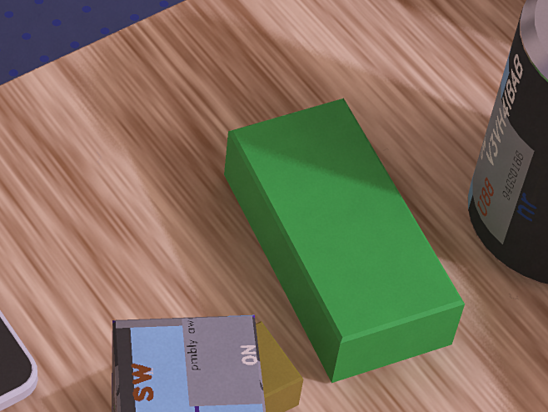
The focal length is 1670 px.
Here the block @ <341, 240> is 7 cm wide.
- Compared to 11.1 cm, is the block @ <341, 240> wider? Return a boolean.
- False
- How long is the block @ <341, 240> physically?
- 13.5 cm.
